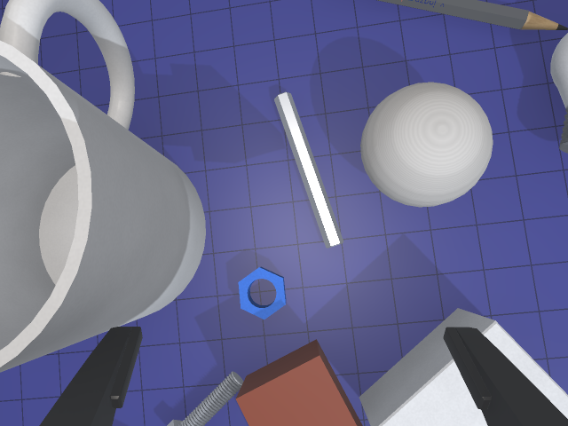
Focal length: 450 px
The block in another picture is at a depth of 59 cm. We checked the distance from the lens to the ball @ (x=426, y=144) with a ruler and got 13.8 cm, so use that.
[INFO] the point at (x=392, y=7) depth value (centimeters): 18.5
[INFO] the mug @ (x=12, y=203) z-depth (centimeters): 15.9
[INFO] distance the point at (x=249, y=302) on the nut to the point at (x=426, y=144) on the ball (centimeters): 8.2
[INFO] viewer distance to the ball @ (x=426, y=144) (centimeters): 13.8
